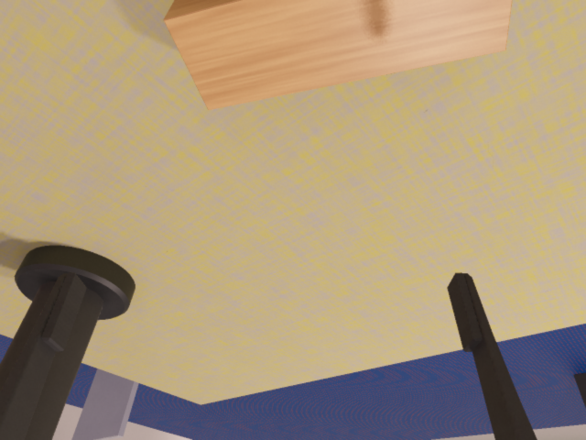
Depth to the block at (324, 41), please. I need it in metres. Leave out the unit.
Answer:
0.15
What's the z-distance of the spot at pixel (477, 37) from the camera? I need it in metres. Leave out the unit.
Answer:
0.14
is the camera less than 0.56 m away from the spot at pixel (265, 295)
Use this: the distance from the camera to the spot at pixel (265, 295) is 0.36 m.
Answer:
Yes.
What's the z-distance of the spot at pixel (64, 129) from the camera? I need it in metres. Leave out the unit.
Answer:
0.23
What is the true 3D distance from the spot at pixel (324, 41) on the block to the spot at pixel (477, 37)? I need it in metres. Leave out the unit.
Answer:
0.05
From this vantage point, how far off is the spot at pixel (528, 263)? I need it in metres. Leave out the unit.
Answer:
0.3
